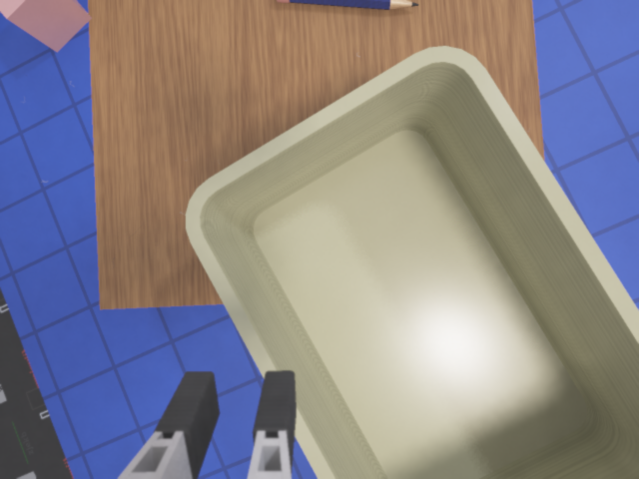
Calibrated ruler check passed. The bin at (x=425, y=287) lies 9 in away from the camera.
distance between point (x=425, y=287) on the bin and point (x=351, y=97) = 5 in
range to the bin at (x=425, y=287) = 9 in
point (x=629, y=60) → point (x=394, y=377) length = 10 in
